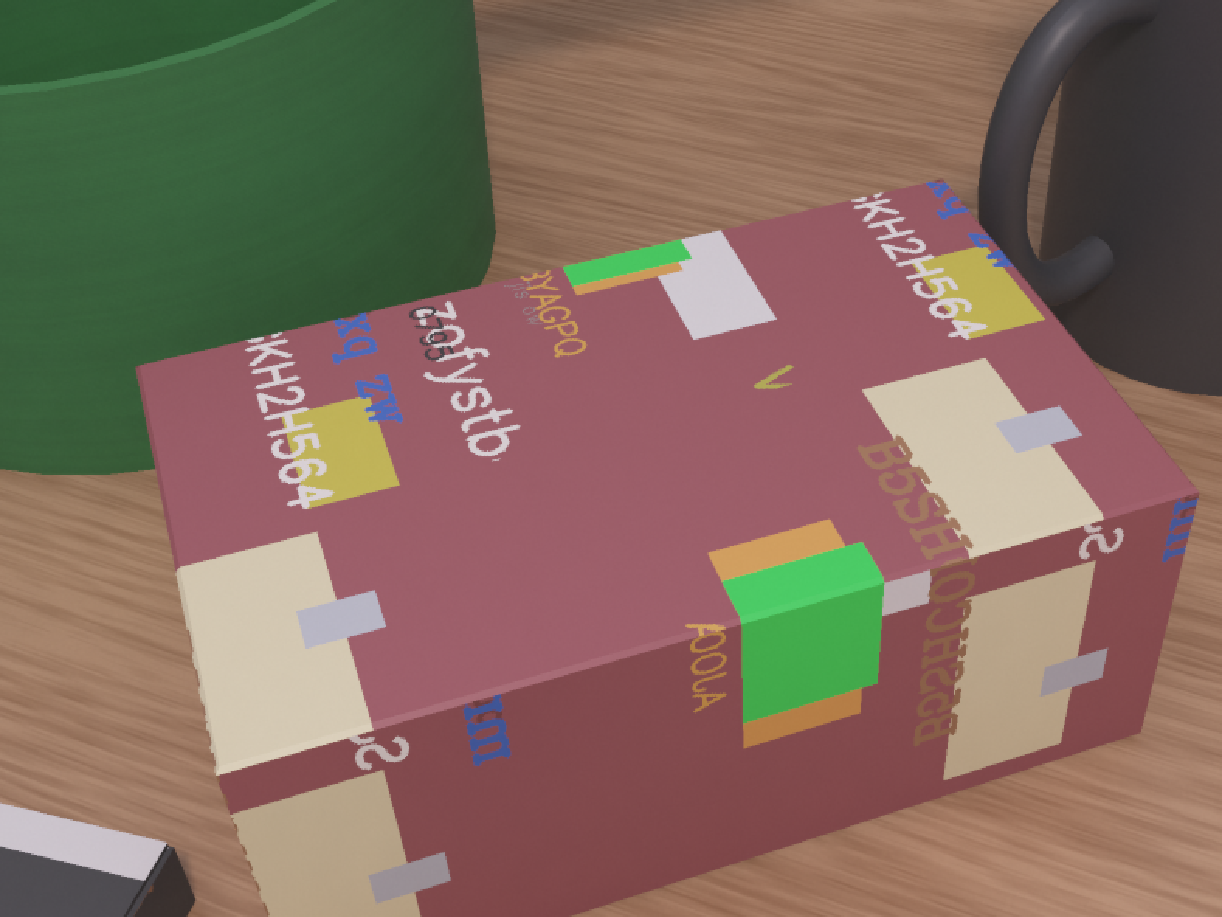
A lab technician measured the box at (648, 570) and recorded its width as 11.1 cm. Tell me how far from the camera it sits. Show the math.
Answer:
Actual size = 11.1 cm, as given
Edges: (198, 691), (1118, 395)
Size in pixels = √((1118 − 198)² + (691 − 395)²) = 966 px
Focal length ≈ 1730 px
Depth = focal length × actual size / size in pixels = 1730 × 11.1 / 966 = 19.9 cm
